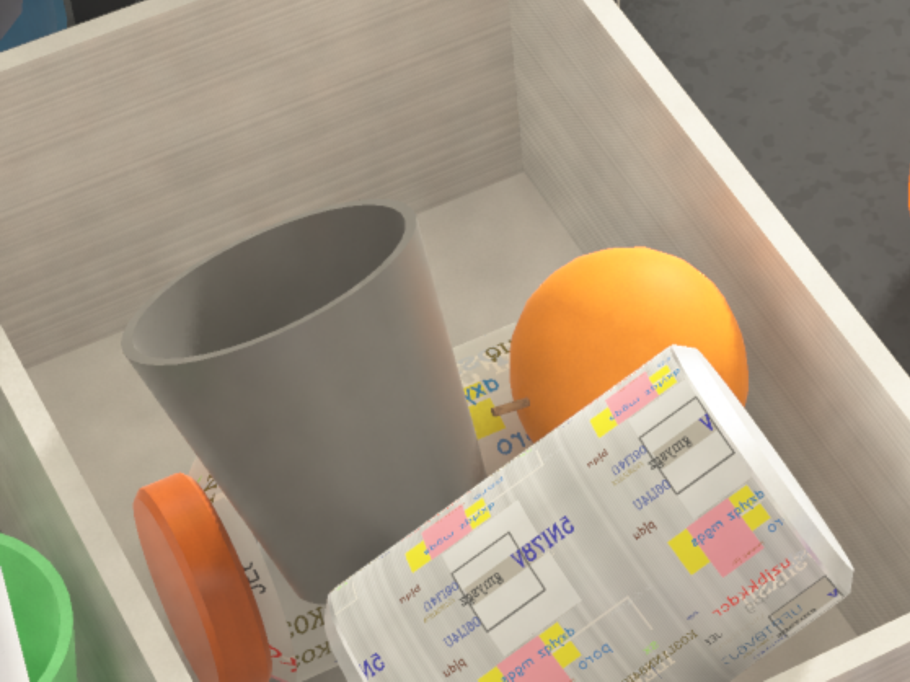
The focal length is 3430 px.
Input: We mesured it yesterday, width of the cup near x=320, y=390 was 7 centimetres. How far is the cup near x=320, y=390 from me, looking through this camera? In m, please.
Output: Around 0.831 meters.
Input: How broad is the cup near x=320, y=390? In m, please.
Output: 0.07 meters.
